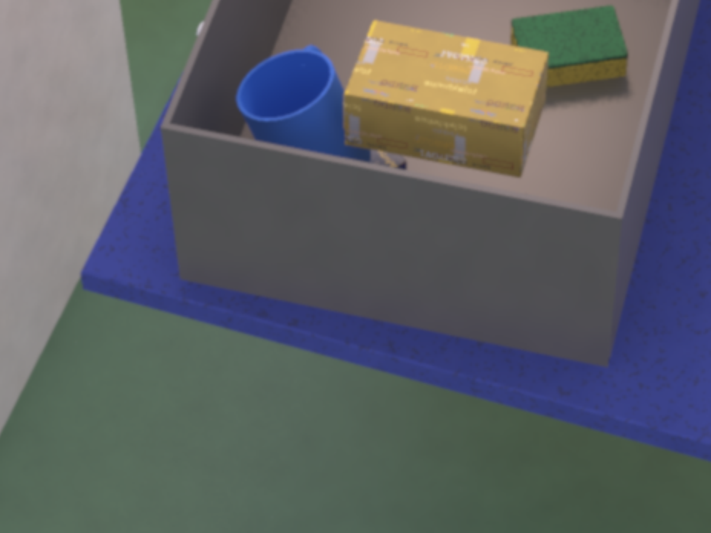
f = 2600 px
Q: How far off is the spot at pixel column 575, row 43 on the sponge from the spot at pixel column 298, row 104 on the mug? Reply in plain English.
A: Straight-line distance, the spot at pixel column 298, row 104 on the mug to the spot at pixel column 575, row 43 on the sponge: 1 ft.
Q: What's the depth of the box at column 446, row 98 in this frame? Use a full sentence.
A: Seen from the camera, the box at column 446, row 98 lies at a depth of 7.4 ft.
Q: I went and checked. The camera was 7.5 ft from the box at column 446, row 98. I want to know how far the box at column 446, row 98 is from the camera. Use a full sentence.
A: The range from the camera to the box at column 446, row 98 is 7.5 ft.
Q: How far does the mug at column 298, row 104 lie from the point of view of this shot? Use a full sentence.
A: The mug at column 298, row 104 is at a depth of 7.9 ft.
